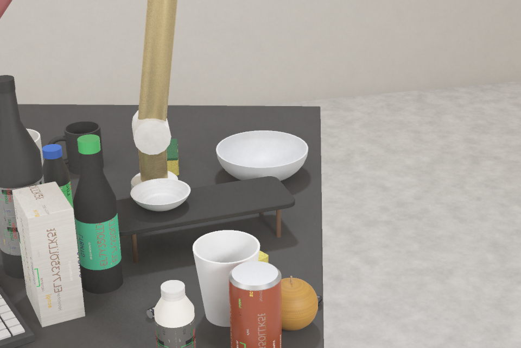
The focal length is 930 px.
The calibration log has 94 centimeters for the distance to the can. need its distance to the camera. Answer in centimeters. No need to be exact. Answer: 94 centimeters.
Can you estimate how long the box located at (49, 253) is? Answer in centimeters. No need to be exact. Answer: 16 centimeters.
